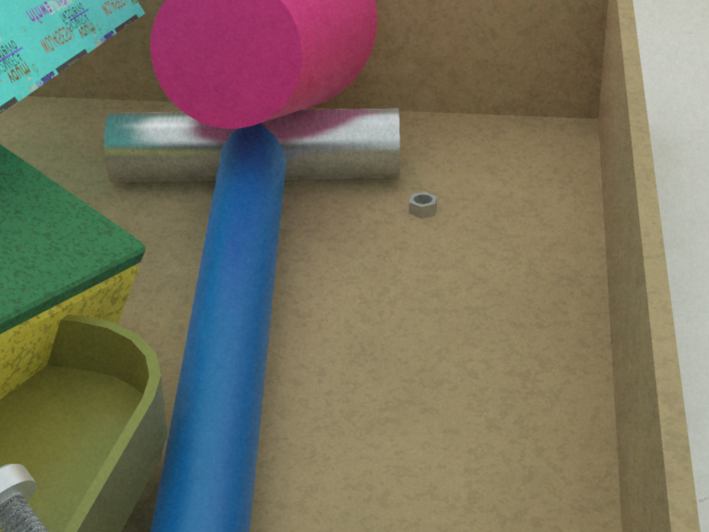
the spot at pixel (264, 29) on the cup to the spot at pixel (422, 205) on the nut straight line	90 mm
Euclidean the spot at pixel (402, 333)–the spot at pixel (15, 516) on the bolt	172 mm
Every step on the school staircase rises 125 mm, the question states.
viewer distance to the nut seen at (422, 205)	486 mm
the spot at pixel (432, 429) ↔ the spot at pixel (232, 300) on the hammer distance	71 mm
